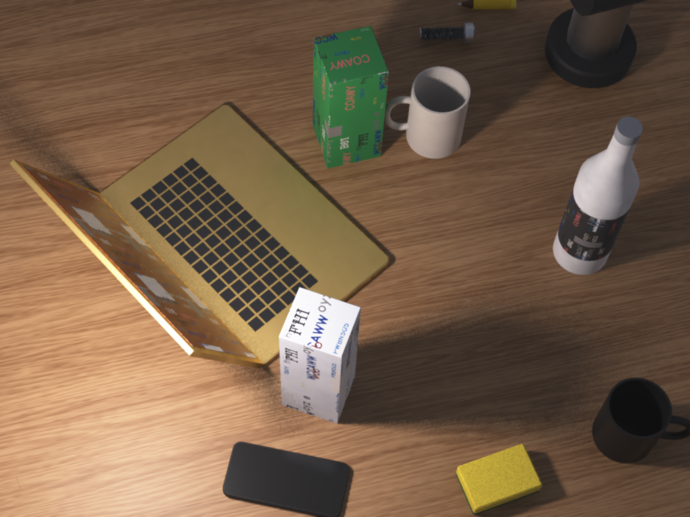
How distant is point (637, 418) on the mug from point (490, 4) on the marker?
2.2 feet
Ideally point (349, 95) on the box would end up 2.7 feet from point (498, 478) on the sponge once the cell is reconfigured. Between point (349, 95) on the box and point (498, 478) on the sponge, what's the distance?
1.7 feet
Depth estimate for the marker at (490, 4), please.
6.3 feet
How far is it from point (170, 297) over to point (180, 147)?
1 foot
